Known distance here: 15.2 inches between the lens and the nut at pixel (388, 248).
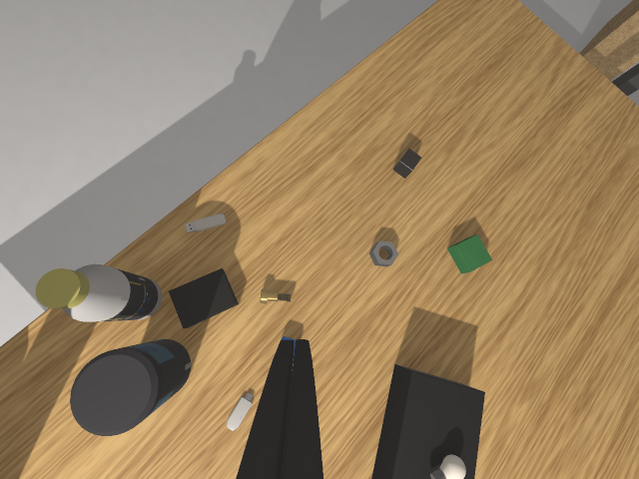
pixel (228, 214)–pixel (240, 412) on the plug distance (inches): 8.6
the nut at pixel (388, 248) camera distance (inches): 15.2
